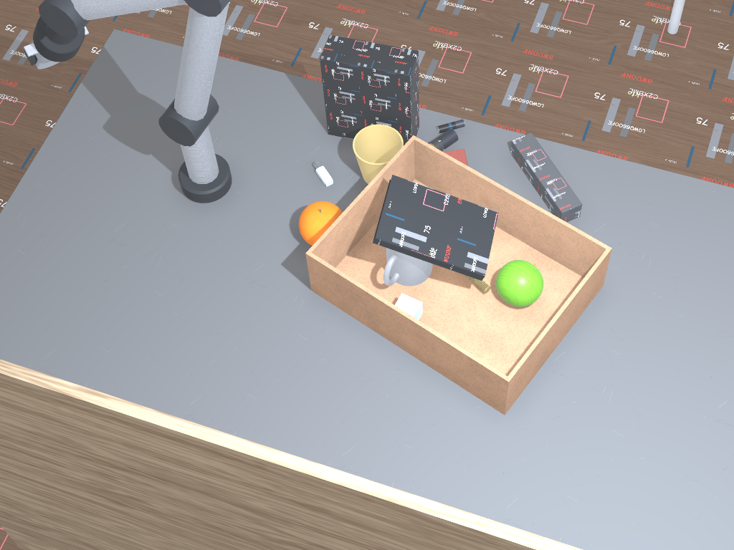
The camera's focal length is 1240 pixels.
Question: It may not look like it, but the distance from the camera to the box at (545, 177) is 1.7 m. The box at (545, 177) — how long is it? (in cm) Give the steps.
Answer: Depth ≈ 170.0 cm (given)
Endpoints: (517, 138), (574, 218)
Span in pixels = √((574 − 517)² + (218 − 138)²) = 98 px
True span = depth × span in pixels / focal length = 170.0 × 98 / 1240 = 13.4 cm
